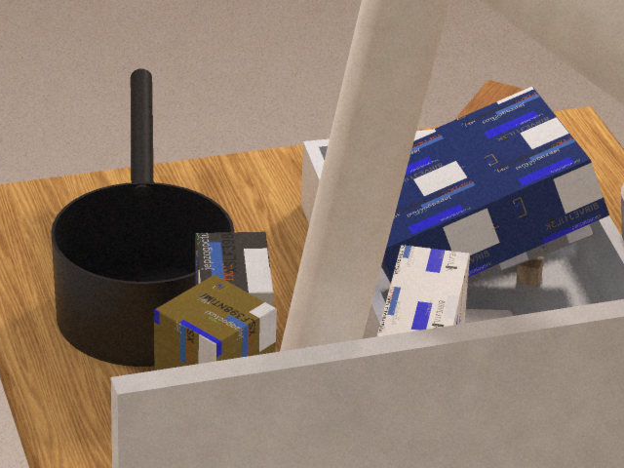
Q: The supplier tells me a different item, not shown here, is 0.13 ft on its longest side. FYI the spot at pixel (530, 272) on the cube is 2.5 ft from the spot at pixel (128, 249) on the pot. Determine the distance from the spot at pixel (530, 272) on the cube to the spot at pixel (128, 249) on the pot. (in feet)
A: As the crow flies, the spot at pixel (530, 272) on the cube to the spot at pixel (128, 249) on the pot is 2.5 ft.
